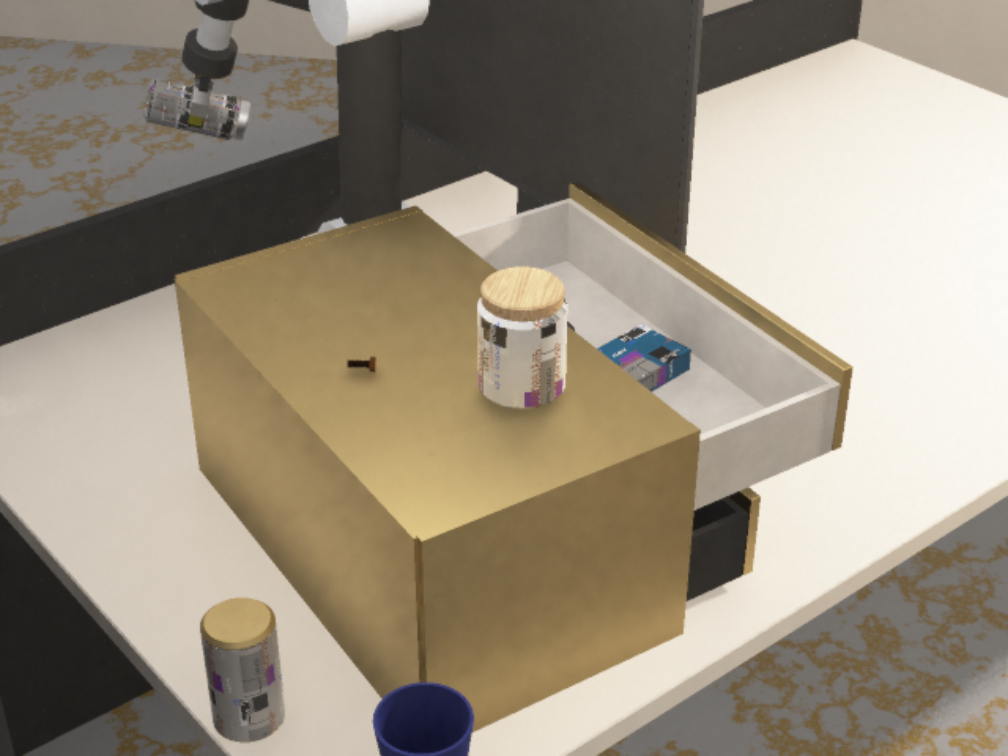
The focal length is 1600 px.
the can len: 0.13 m.
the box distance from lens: 1.68 m.
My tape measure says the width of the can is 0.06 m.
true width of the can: 0.06 m.
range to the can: 1.3 m.
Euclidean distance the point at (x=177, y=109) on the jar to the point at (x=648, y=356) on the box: 0.89 m.
